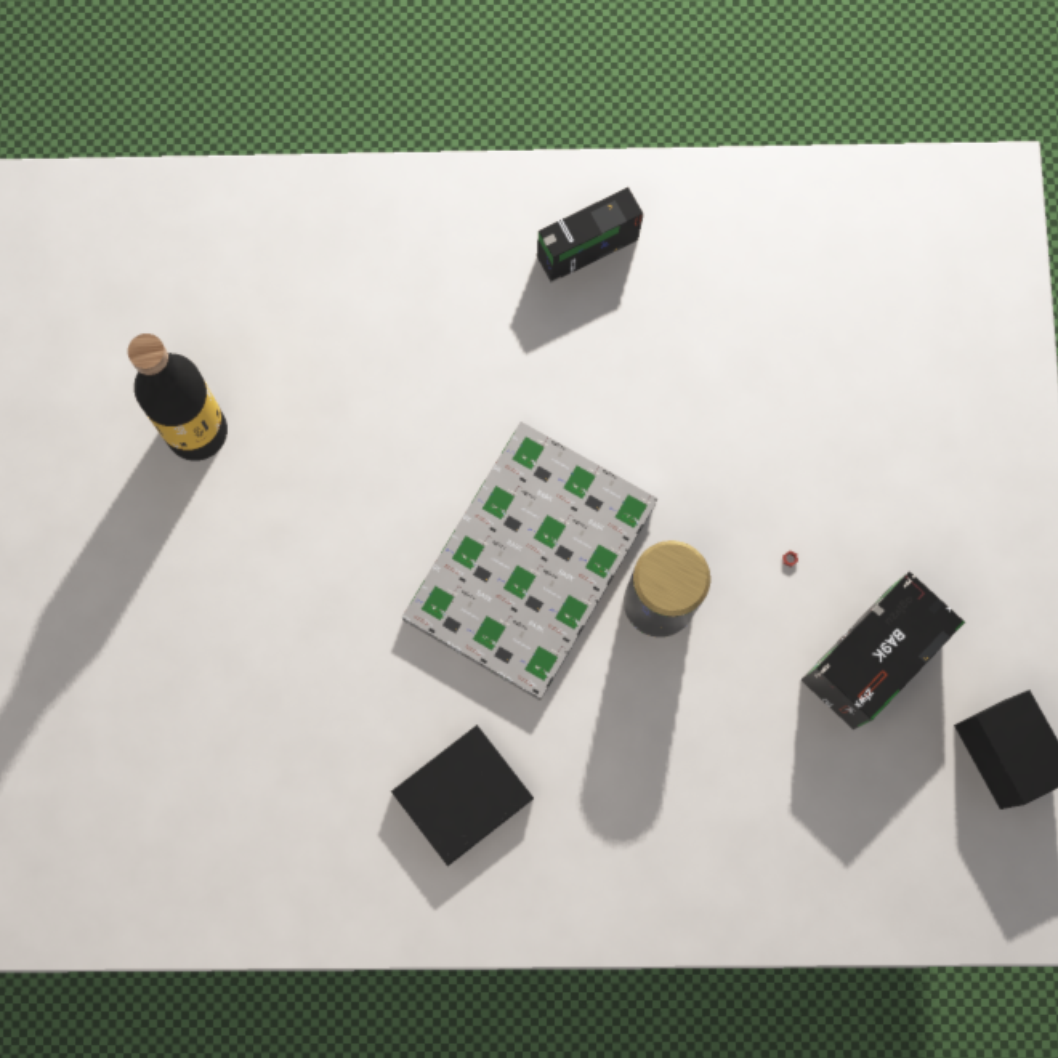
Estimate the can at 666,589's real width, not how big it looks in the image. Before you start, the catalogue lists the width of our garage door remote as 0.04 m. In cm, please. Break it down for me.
Depth ≈ 141.3 cm
Edge pixels: (633, 572), (699, 605)
Apparent span = √((699 − 633)² + (605 − 572)²) = 74 px
Focal length ≈ 1660 px
Actual span = depth × apparent span / focal length = 141.3 × 74 / 1660 = 6.3 cm
